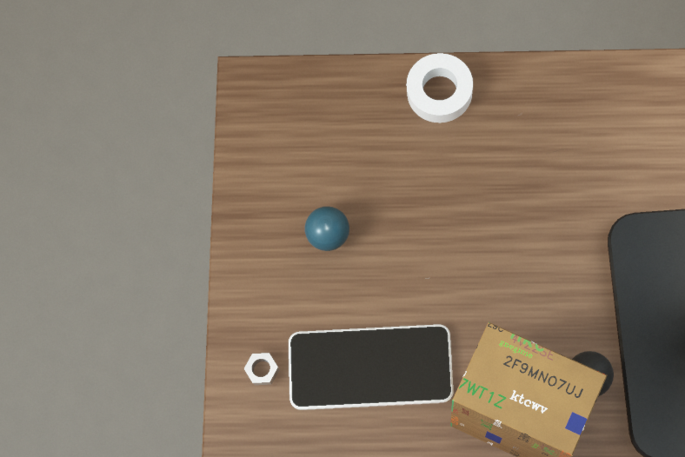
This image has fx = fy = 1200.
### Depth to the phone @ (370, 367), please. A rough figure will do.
I'd say 1.04 m.

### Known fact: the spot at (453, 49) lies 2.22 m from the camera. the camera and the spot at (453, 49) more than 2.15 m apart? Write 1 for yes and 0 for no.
1

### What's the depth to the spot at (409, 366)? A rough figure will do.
The camera is 1.13 m from the spot at (409, 366).

